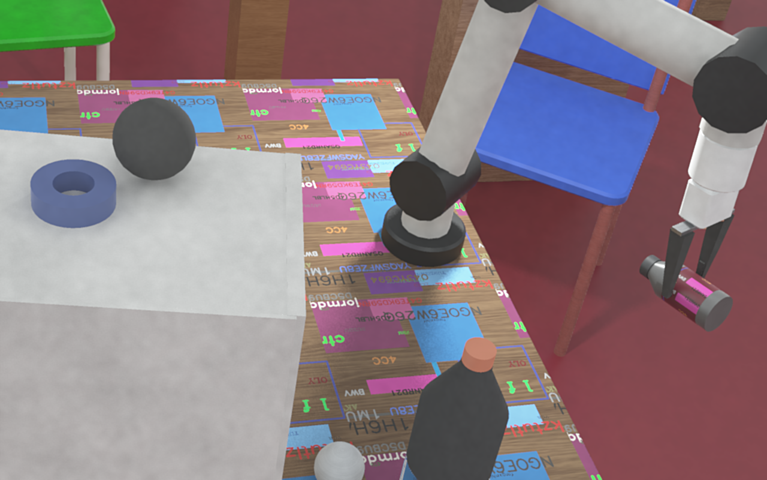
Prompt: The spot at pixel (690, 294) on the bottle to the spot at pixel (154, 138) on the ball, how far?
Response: That's roughly 79.7 centimetres.

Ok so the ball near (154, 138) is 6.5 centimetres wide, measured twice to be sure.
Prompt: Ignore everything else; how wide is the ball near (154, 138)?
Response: 6.5 centimetres wide.

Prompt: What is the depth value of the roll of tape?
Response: 88.5 centimetres.

